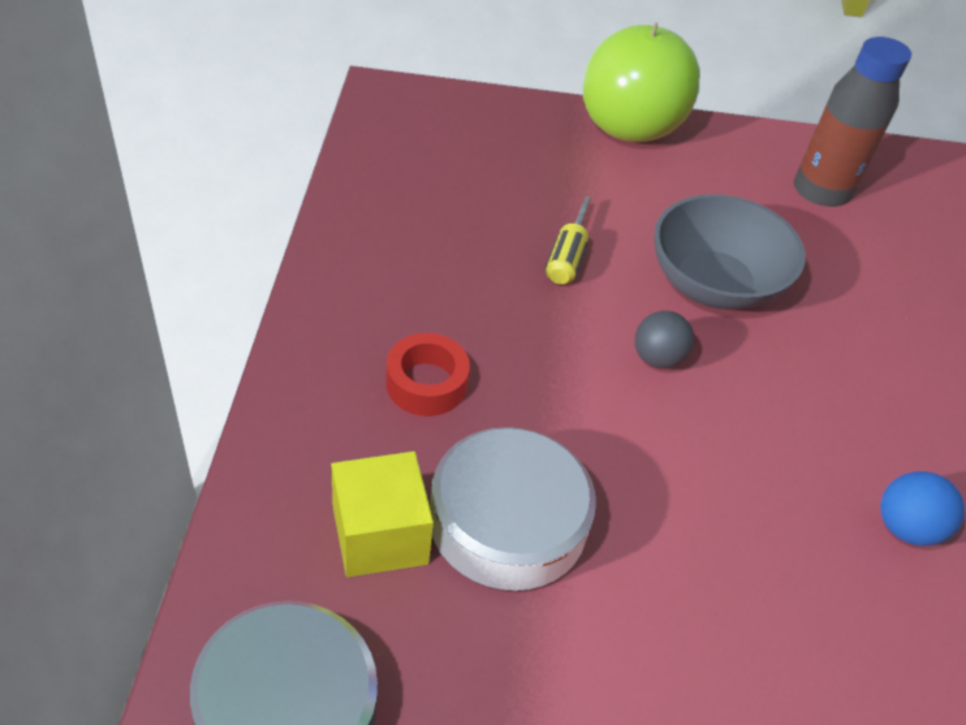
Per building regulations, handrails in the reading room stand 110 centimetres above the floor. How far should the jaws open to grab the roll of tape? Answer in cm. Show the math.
Distance ≈ 59.2 cm
Opposite edges: (387, 372), (468, 377)
Span in the image = √((468 - 387)² + (377 - 372)²) = 81 px
Focal length ≈ 1020 px
Actual span = distance · span in the image / focal length = 59.2 · 81 / 1020 = 4.7 cm
